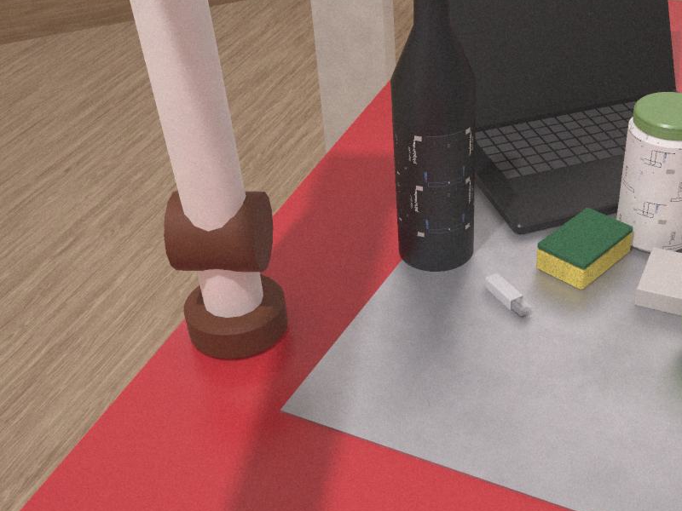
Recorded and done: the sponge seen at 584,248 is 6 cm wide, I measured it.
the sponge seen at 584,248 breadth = 6 cm
